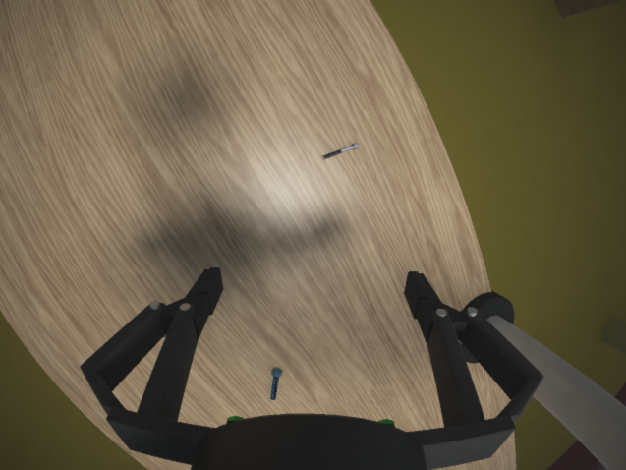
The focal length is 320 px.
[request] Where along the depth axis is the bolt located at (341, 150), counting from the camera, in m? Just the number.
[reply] 0.257
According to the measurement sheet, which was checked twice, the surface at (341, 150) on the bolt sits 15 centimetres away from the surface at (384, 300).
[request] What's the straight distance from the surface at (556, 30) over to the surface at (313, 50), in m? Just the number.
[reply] 2.037
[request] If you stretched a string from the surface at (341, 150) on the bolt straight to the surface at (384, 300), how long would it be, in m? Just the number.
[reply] 0.15
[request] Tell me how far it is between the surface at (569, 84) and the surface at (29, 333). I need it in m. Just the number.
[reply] 2.338
